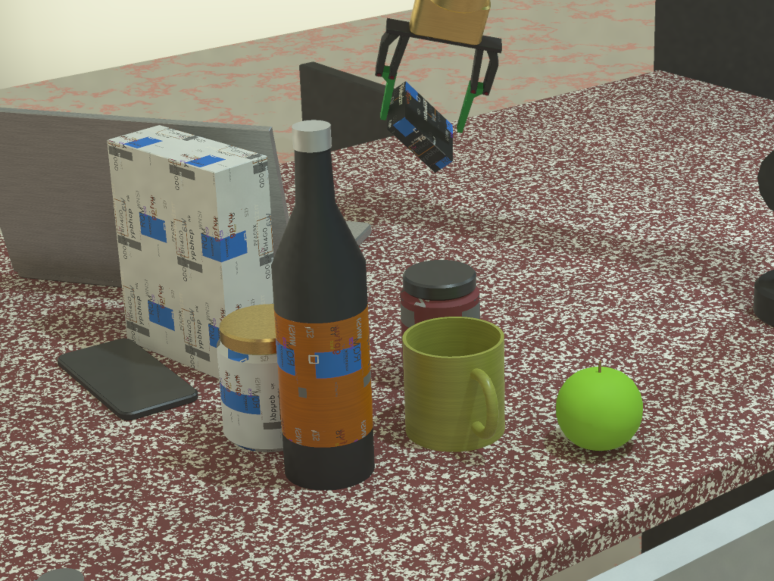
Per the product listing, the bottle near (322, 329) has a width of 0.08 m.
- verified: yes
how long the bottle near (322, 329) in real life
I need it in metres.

0.33 m.

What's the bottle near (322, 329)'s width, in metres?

The answer is 0.08 m.

